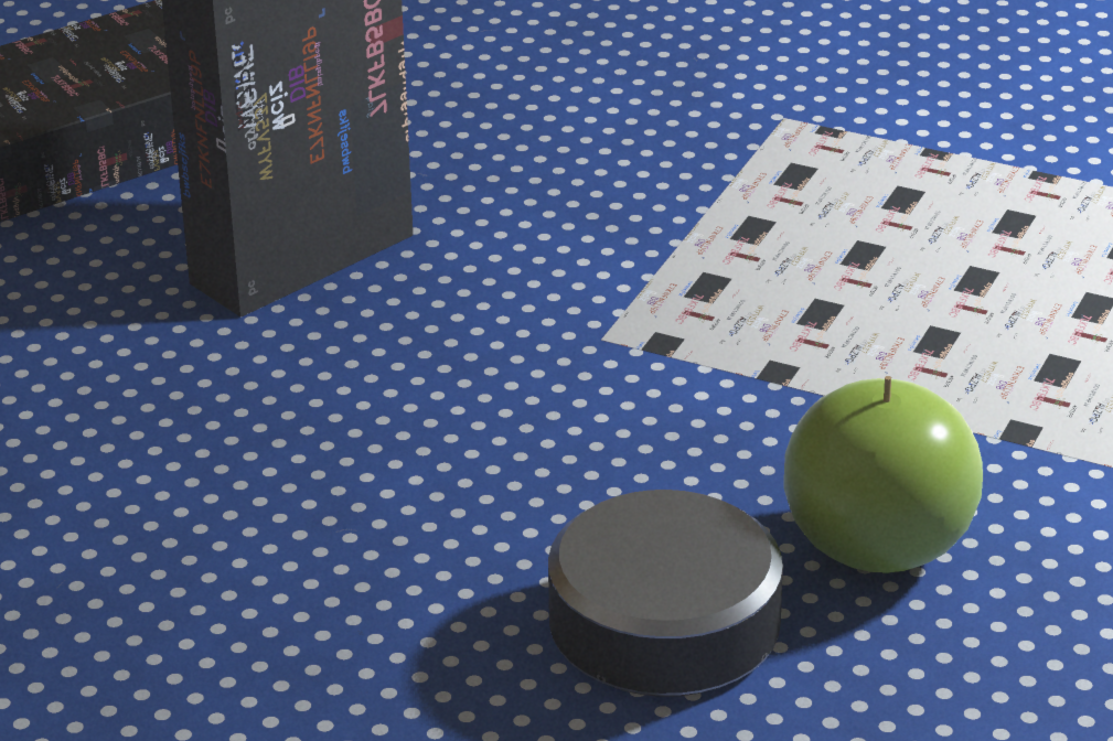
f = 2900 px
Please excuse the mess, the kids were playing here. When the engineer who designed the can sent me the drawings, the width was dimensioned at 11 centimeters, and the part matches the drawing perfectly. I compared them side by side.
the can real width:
11 centimeters
